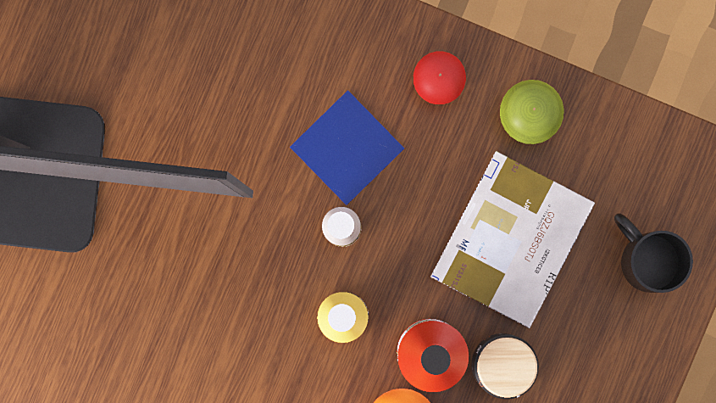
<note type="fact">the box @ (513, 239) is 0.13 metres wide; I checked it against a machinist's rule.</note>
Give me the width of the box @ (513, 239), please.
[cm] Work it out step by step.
Physical size = 13.0 cm (given)
There's nothing to calculate: the width is 13.0 cm.
